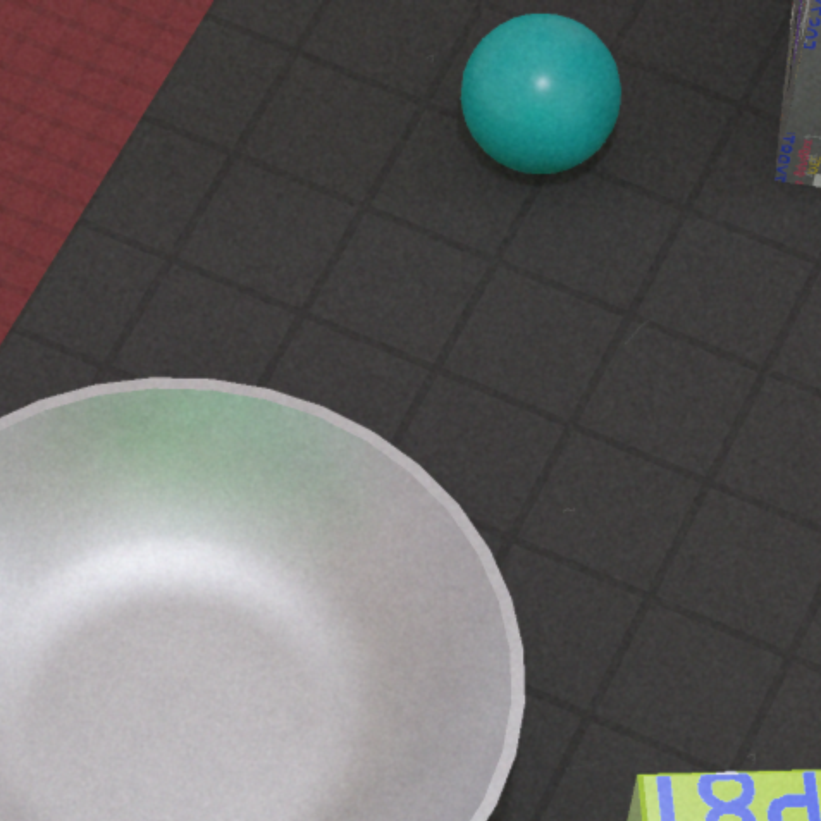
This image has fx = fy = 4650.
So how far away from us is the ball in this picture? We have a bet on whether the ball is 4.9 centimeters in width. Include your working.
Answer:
Physical span ≈ 3.9 cm
Edge pixels: (462, 93), (620, 93)
Apparent span = 620 − 462 = 158 px
Distance = focal length × physical span / apparent span = 4650 × 3.9 / 158 = 114.8 cm
